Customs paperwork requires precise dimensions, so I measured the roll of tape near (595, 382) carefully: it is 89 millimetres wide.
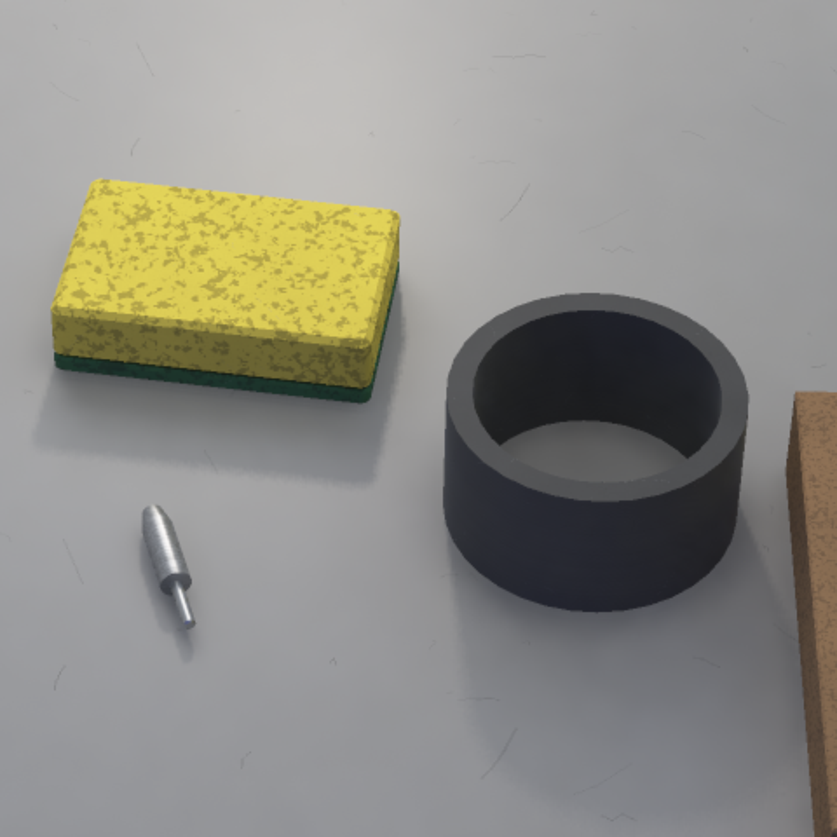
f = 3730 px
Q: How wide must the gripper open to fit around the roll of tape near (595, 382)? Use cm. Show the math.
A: Physical size = 8.9 cm (as stated)
There's nothing to calculate: the width is 8.9 cm.
